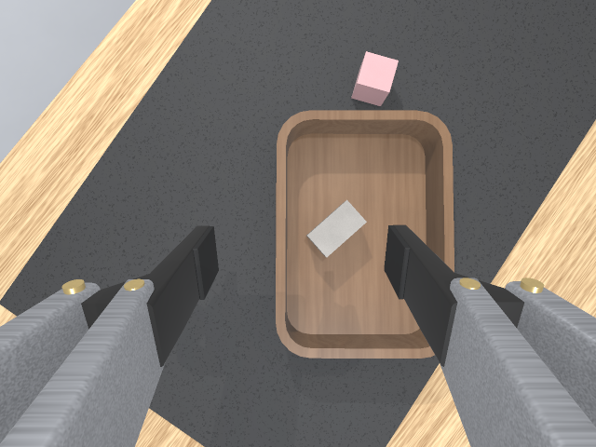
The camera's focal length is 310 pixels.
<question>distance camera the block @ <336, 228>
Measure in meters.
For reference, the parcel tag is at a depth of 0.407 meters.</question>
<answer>0.257 meters</answer>
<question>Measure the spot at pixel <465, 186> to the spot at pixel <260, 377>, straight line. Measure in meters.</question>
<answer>0.257 meters</answer>
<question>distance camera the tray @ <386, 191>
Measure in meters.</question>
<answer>0.285 meters</answer>
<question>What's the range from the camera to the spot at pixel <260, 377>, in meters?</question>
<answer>0.282 meters</answer>
